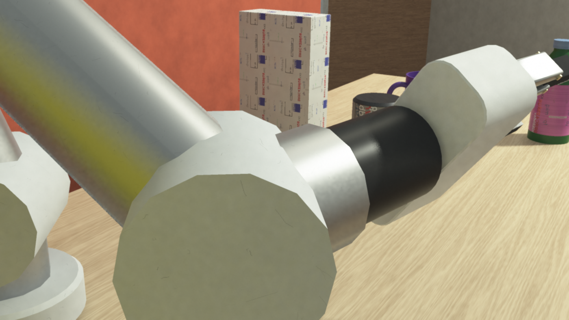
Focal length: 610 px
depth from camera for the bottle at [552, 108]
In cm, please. 102.7
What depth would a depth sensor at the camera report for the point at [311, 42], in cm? 92.1
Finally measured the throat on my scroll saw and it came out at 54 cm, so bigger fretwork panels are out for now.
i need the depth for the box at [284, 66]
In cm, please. 95.6
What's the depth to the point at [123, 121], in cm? 29.8
